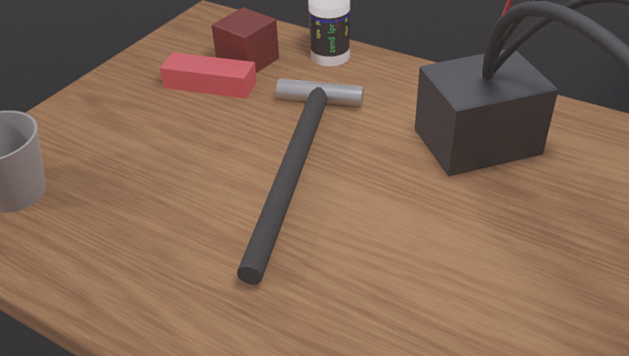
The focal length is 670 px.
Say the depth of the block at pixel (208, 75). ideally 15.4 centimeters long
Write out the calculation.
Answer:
Real size ≈ 12.7 cm
Edge pixels: (160, 69), (256, 81)
Size in the image = √((256 − 160)² + (81 − 69)²) = 97 px
Depth = focal length × real size ÷ size in the image = 670 × 12.7 ÷ 97 = 87.7 cm
